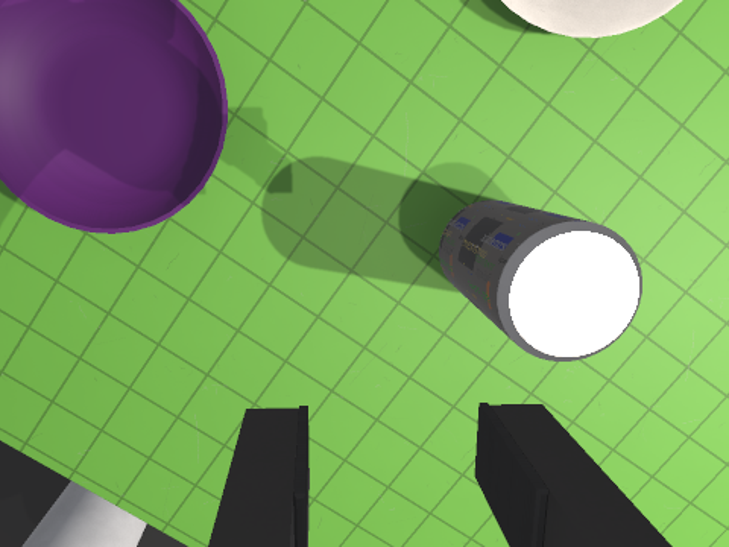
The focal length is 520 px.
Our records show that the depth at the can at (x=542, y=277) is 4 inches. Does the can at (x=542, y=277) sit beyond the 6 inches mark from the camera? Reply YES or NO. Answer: NO.
